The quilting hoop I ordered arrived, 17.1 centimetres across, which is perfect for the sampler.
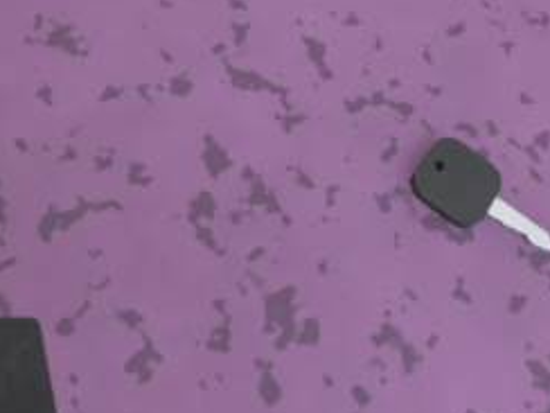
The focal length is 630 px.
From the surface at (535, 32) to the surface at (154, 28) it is 14.1 centimetres.
